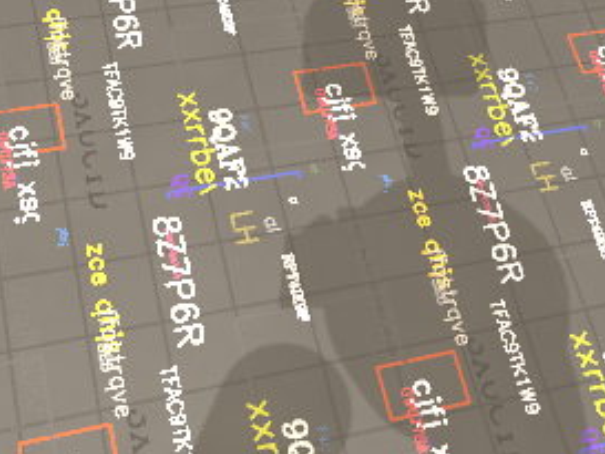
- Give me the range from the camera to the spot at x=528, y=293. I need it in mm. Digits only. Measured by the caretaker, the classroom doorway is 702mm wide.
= 391
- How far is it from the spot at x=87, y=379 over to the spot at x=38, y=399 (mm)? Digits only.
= 21
